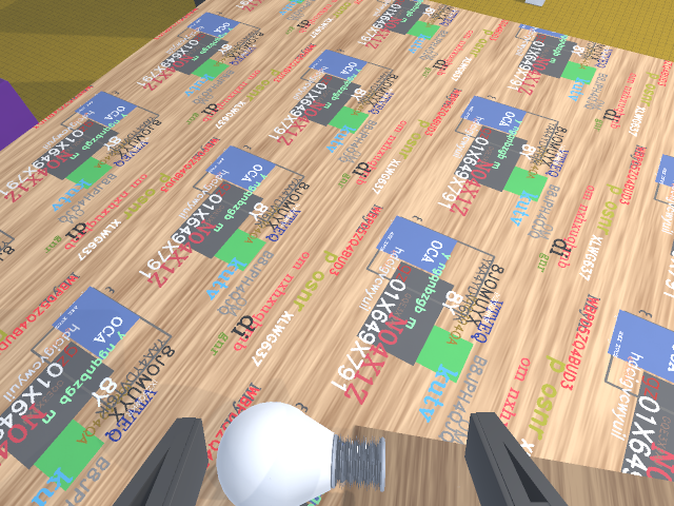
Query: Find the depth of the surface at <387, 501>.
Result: approximately 23.9 cm
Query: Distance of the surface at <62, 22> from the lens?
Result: approximately 180.2 cm
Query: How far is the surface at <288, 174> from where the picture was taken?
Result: approximately 37.5 cm
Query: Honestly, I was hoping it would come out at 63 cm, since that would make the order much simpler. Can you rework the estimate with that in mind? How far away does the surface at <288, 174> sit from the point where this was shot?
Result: approximately 37.5 cm
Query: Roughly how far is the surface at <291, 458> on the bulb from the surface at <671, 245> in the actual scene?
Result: approximately 30.2 cm
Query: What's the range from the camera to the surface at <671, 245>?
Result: approximately 32.2 cm
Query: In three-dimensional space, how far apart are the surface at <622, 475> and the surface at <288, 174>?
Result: approximately 30 cm
